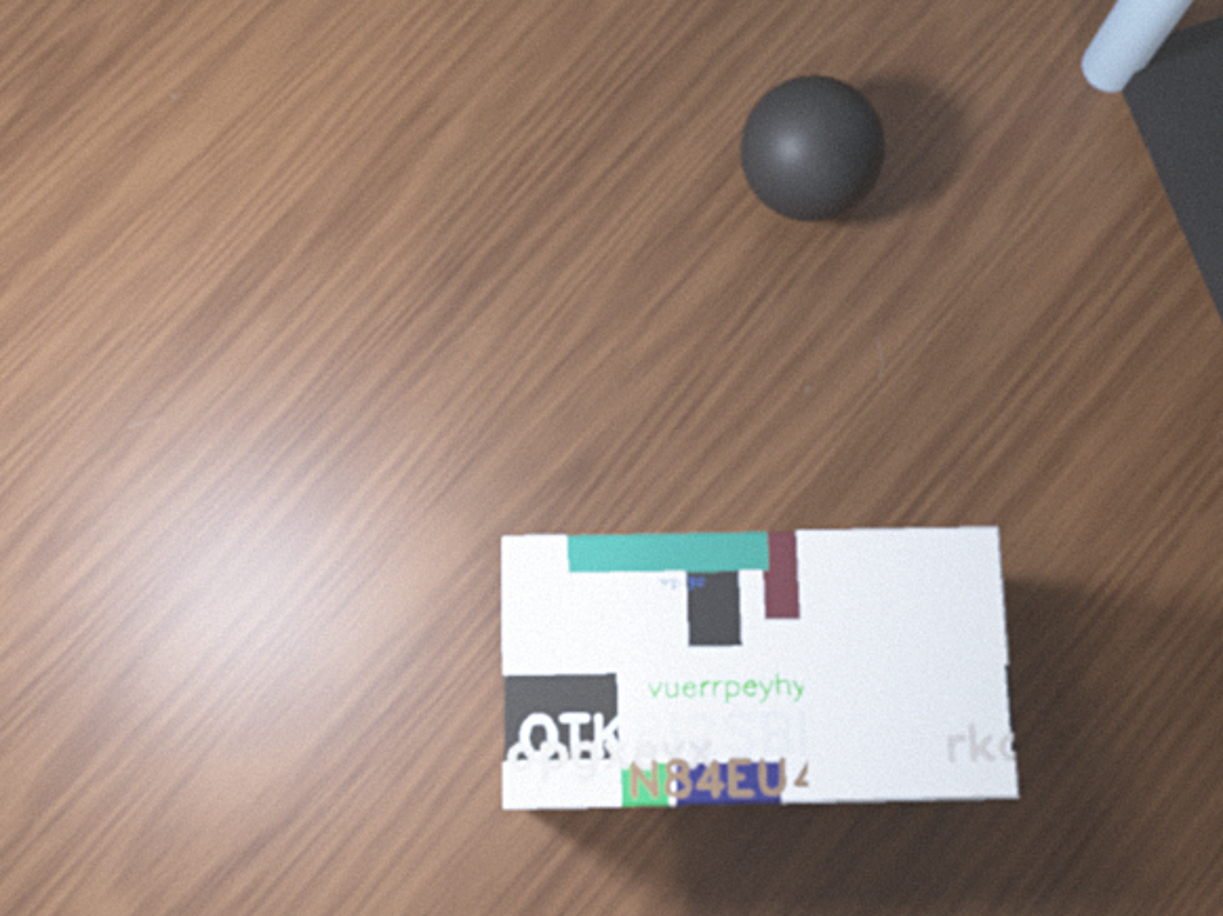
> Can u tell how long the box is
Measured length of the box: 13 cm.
That's given as 13 cm.
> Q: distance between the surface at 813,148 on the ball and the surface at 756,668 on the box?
Straight line: 16.5 cm.
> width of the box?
6.9 cm wide.
